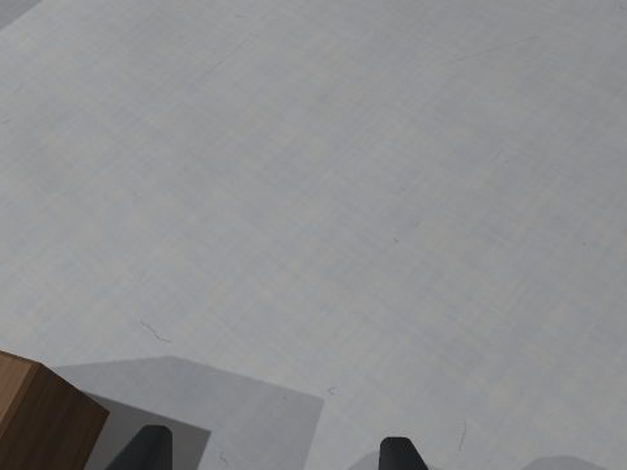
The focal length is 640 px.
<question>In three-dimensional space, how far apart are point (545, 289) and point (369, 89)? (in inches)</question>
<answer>It's about 3.3in.</answer>
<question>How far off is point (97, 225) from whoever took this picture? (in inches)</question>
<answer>Close to 7.4in.</answer>
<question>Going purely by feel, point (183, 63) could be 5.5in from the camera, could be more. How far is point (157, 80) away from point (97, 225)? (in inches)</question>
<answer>It's about 2.3in.</answer>
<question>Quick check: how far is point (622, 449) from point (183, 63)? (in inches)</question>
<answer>I get 6.8in.</answer>
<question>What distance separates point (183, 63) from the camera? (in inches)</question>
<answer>Maybe 8.6in.</answer>
